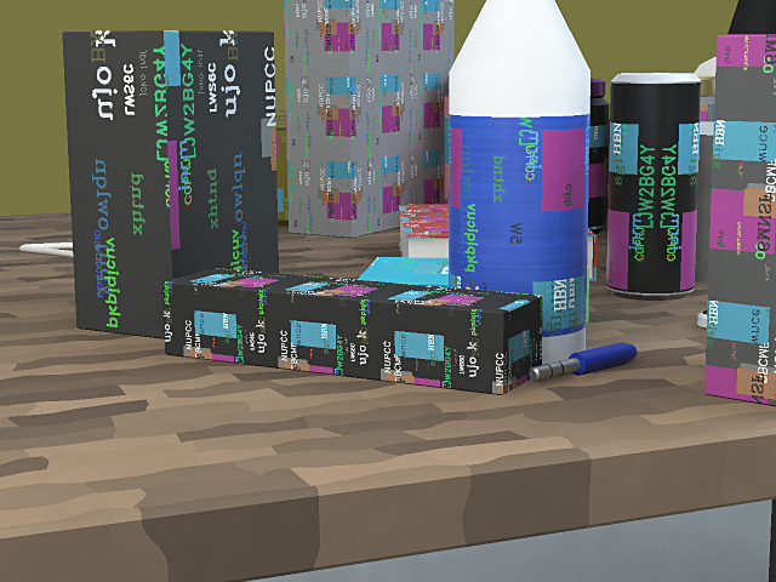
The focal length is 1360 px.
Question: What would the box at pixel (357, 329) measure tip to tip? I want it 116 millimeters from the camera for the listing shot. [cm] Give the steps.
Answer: Distance ≈ 65.2 cm
Opposite edges: (164, 315), (541, 346)
Span in the image = √((541 − 164)² + (346 − 315)²) = 378 px
Real span = distance × span in the image / focal length = 65.2 × 378 / 1360 = 18.1 cm
